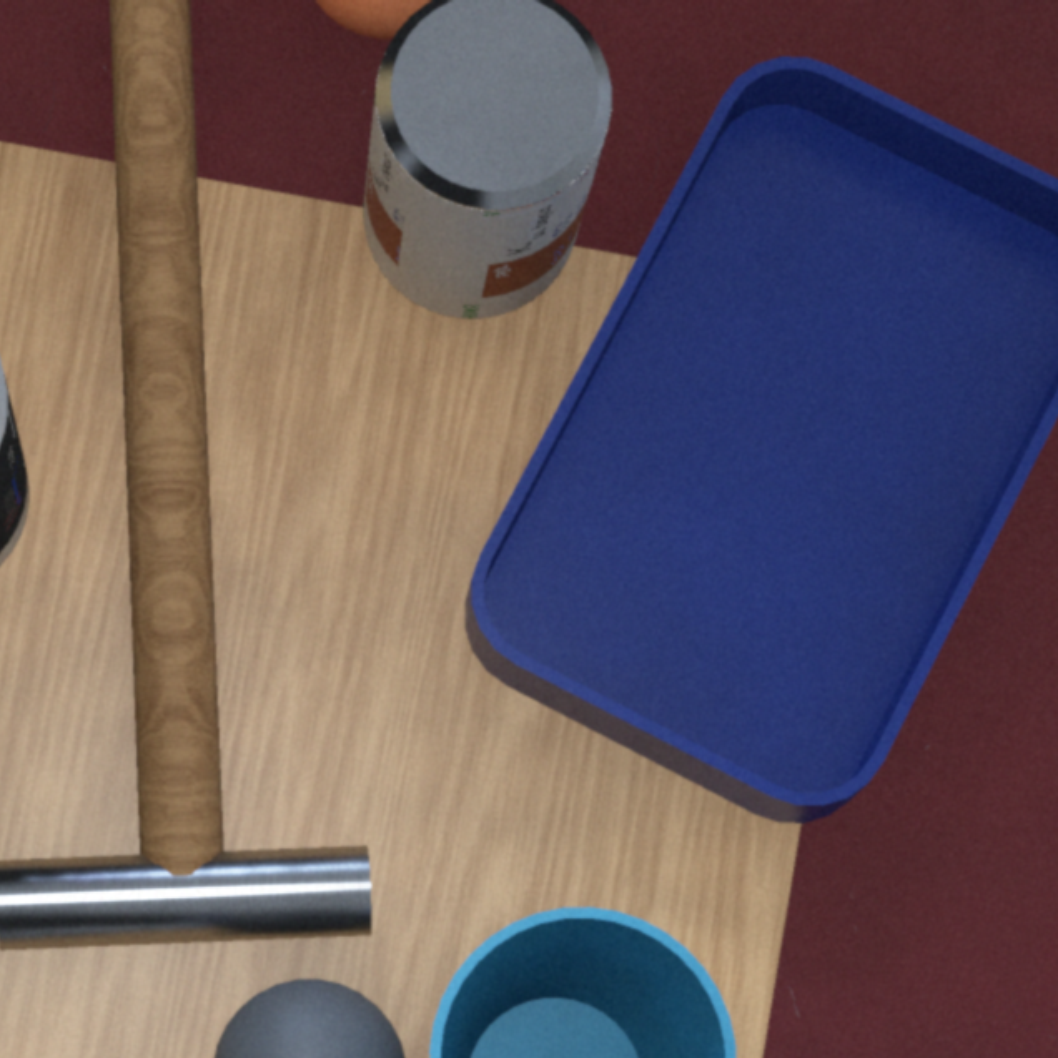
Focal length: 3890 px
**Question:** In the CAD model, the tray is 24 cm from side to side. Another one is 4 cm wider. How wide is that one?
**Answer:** That would be 28 cm.

